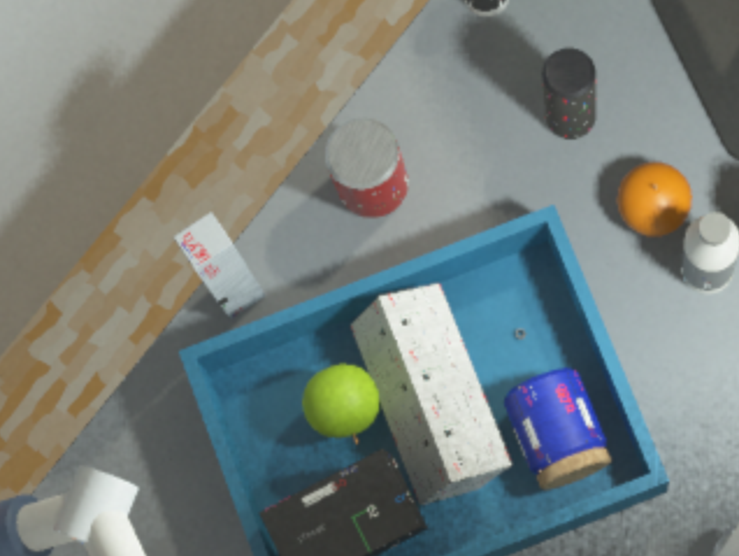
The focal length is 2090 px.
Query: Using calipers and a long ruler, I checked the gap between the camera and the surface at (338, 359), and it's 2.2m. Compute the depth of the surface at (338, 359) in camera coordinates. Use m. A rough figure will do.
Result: 2.2m
